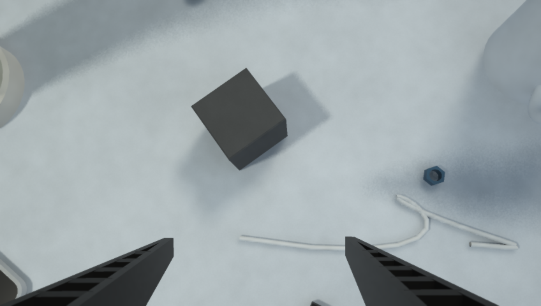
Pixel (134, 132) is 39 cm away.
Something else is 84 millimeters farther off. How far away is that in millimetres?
474 millimeters.
